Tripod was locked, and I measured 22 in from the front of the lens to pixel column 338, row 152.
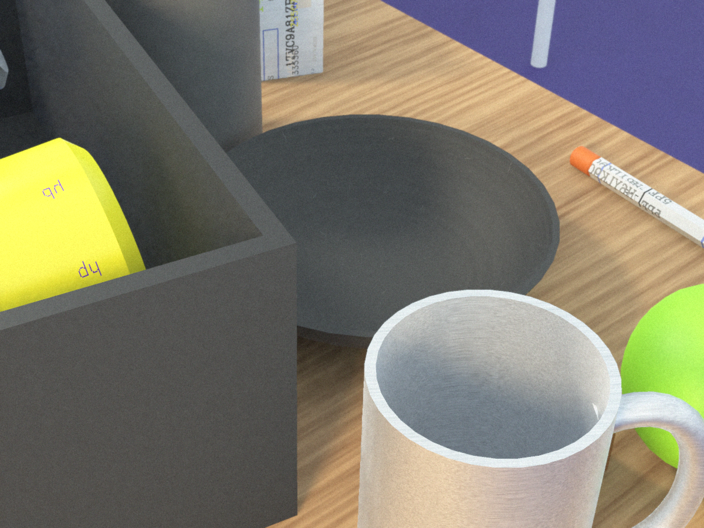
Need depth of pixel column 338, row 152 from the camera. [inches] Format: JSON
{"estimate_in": 22}
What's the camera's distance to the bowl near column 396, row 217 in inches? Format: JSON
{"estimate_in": 21.6}
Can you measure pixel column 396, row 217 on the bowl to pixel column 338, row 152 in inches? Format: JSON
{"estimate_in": 1.6}
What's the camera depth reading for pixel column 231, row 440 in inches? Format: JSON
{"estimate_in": 15.1}
